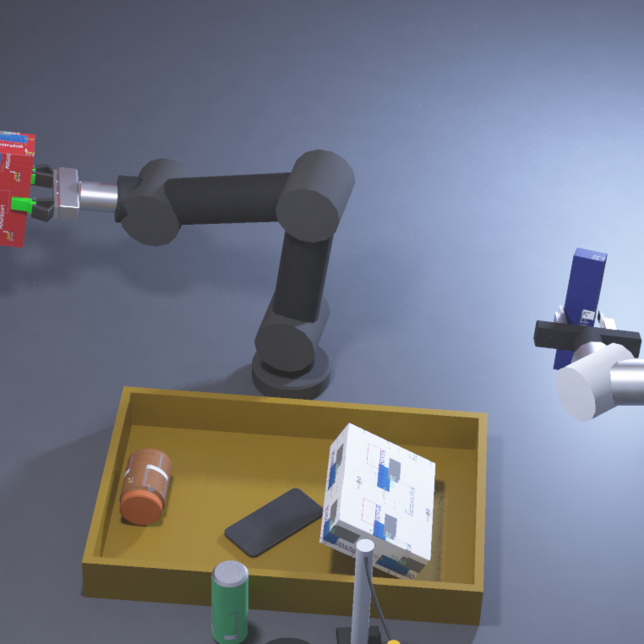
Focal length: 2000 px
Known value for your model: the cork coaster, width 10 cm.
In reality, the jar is 7 cm wide.
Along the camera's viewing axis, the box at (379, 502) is 309 cm out.
